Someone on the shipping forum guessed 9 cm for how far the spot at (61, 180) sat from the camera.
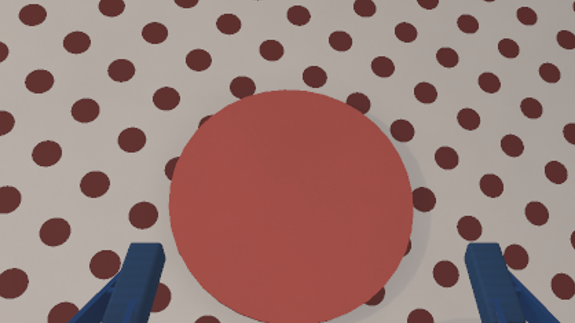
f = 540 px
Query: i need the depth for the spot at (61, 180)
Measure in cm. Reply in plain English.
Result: About 20 cm from the camera.
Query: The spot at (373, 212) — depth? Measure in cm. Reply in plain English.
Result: Approximately 20 cm.
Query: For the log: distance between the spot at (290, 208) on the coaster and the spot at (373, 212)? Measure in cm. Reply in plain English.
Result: Roughly 3 cm in a straight line.
